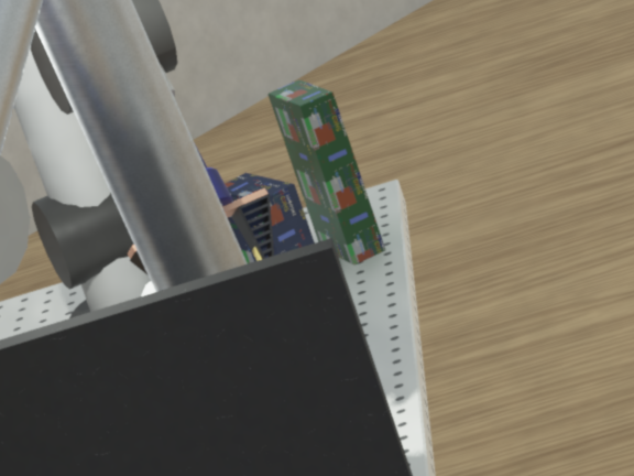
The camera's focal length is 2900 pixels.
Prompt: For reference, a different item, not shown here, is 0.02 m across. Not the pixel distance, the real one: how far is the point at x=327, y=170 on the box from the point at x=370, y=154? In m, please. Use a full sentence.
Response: The 3D distance between the point at x=327, y=170 on the box and the point at x=370, y=154 comes to 2.76 m.

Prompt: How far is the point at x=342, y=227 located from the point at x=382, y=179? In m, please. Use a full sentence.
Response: Between the point at x=342, y=227 and the point at x=382, y=179, the distance is 2.59 m.

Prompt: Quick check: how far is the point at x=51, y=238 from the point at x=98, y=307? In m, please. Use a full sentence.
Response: Going straight from the point at x=51, y=238 to the point at x=98, y=307 covers 0.09 m.

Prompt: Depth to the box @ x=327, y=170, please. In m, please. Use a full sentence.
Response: Relative to the camera, the box @ x=327, y=170 sits at a depth of 2.83 m.

